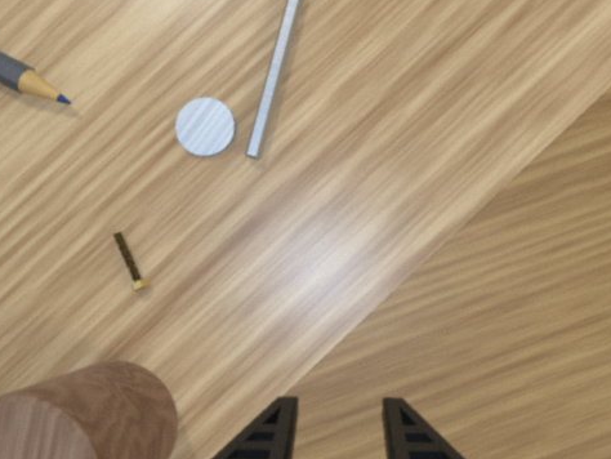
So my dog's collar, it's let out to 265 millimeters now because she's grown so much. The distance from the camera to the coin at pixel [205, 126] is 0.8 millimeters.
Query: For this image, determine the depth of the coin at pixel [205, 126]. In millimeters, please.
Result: 0.8 millimeters can't be right. It looks like about 194 millimeters.
